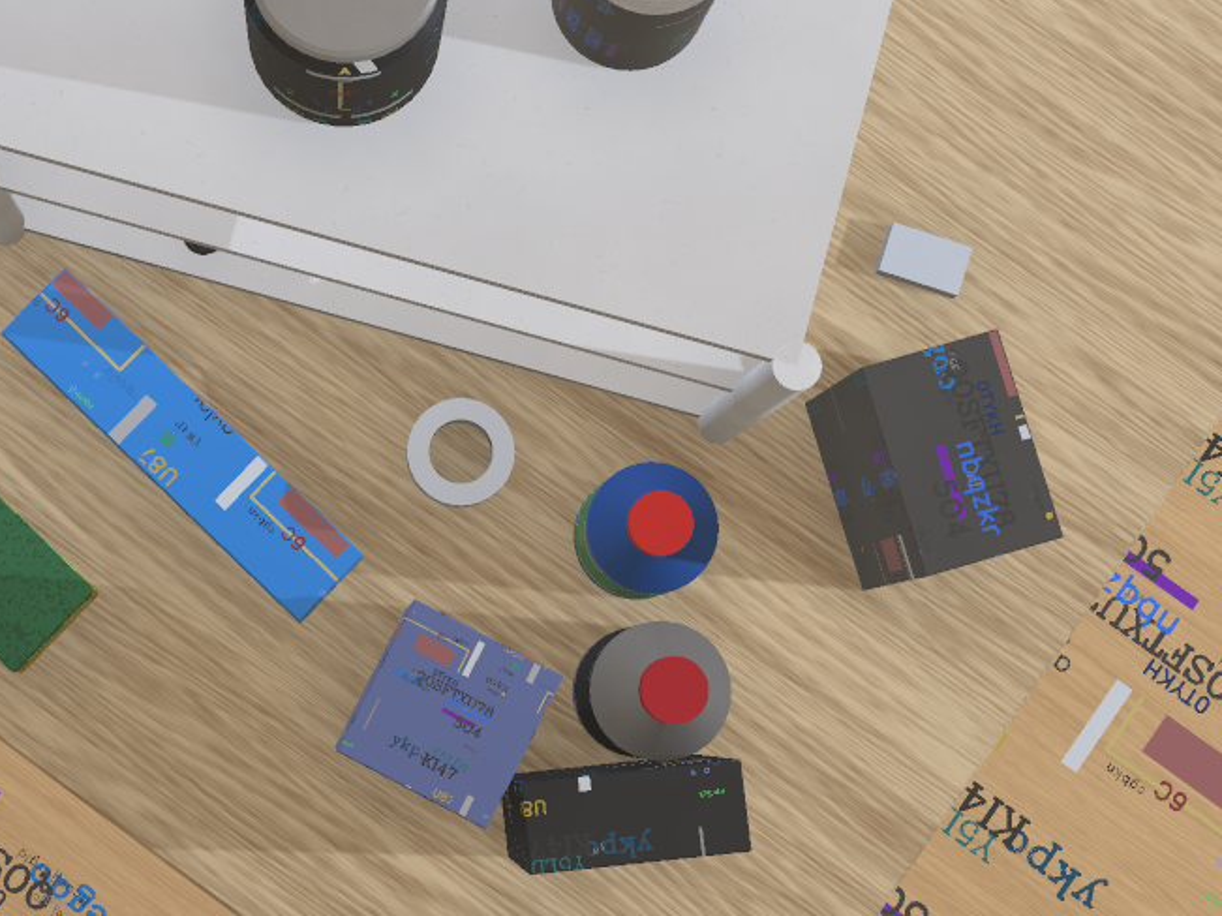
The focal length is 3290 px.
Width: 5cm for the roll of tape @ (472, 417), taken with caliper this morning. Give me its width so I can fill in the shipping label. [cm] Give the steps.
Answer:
True size = 5.0 cm (your figure)
There's nothing to calculate: the width is 5.0 cm.
